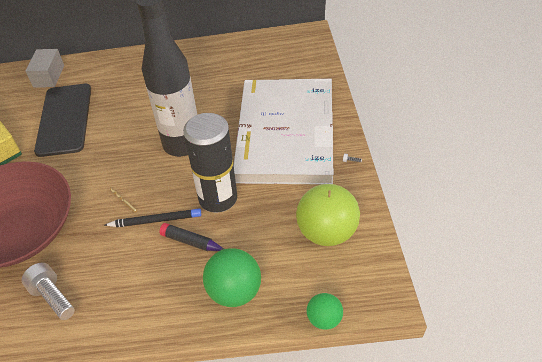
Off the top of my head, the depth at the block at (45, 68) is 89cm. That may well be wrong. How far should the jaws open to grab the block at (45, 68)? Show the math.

Distance: about 92.3 cm
Endpoints: (26, 68), (63, 68)
Apparent span = 63 - 26 = 37 px
Focal length: about 540 px
Real span = distance * apparent span / focal length = 92.3 * 37 / 540 = 6.3 cm
